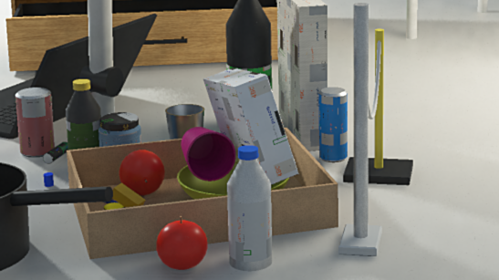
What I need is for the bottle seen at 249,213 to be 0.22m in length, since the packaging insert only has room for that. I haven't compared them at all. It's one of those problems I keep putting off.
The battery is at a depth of 2.22m.
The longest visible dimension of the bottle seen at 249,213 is 0.19m.
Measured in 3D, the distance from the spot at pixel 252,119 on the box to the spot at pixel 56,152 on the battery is 0.52m.
